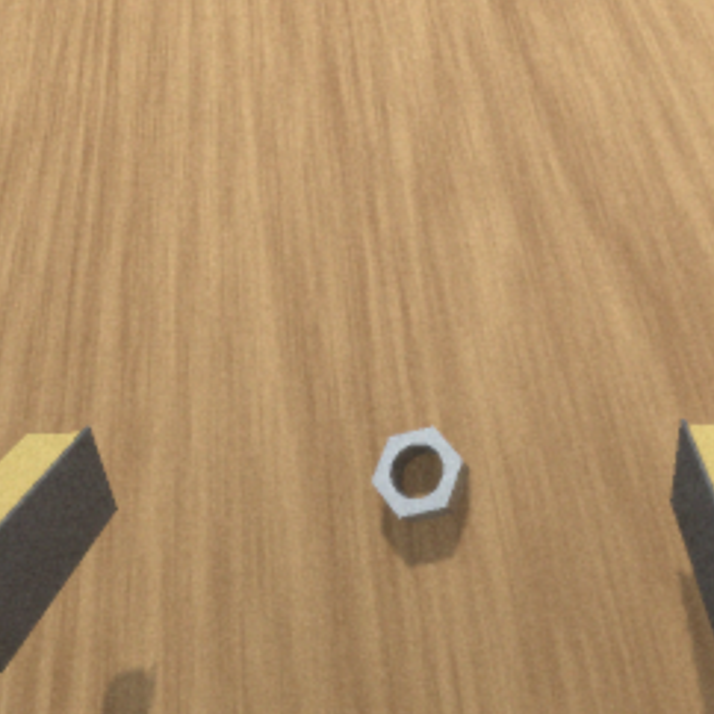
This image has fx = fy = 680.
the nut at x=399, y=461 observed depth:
14 centimeters.
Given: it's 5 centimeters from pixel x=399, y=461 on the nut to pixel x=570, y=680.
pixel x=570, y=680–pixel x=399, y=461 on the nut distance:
5 centimeters.
